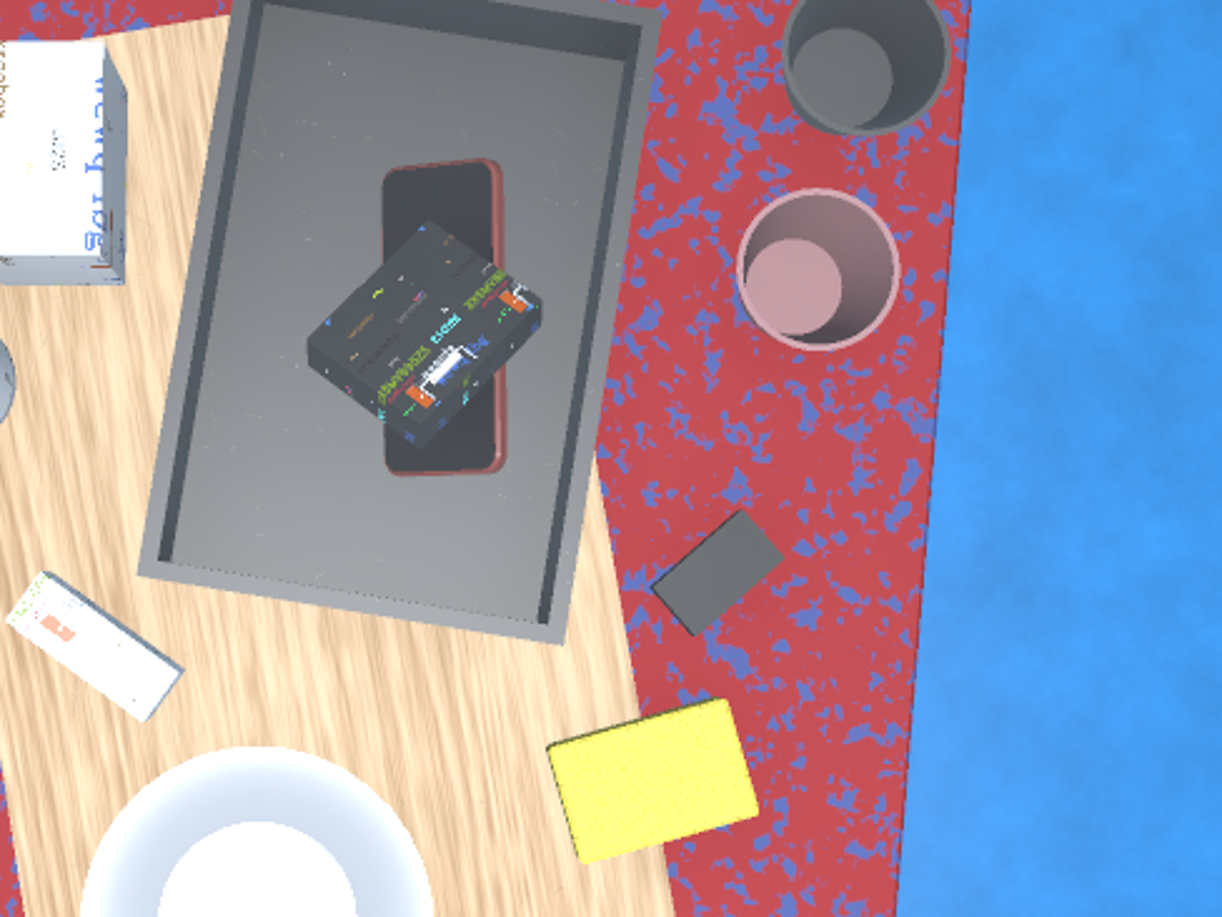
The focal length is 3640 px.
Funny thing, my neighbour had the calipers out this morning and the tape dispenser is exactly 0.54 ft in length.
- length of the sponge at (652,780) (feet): 0.3
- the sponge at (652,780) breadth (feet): 0.2
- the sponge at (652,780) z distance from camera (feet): 5.7
